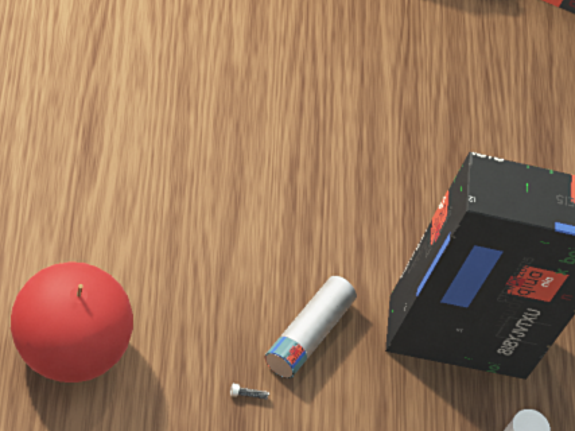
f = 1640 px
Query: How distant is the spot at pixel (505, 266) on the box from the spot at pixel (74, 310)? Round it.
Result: 24 centimeters.
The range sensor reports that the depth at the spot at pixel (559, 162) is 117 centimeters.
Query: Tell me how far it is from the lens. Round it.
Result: 117 centimeters.
